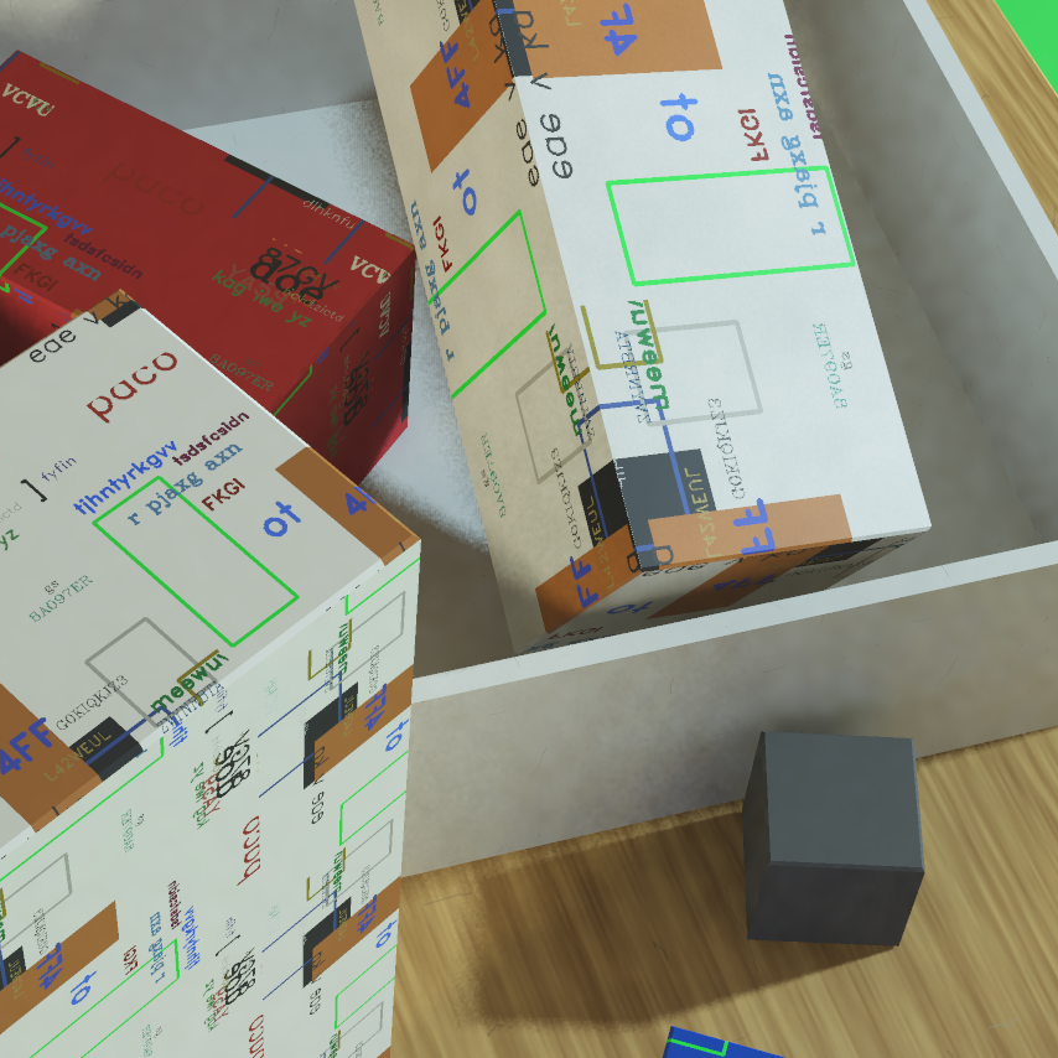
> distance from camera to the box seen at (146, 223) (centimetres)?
68.2
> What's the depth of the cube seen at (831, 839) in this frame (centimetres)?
63.4
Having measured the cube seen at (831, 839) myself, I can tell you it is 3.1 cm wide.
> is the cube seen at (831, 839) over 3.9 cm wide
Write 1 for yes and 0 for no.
0
